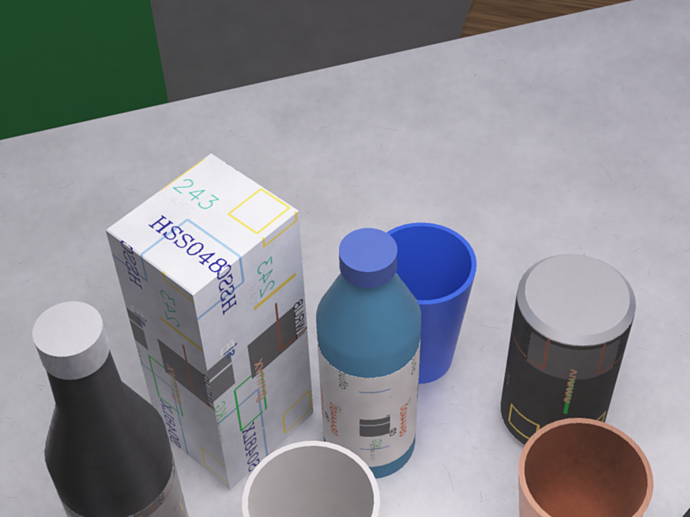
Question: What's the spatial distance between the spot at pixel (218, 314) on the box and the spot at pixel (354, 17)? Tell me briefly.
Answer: I'd say 1.819 m.

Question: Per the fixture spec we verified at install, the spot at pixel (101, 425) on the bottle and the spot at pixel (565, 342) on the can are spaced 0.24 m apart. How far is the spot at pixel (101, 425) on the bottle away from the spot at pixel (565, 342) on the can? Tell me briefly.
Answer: From what you told me, 0.24 m.

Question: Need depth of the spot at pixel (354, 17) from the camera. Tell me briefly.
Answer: The depth is 2.207 m.

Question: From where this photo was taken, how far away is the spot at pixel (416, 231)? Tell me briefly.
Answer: That's 0.679 m.

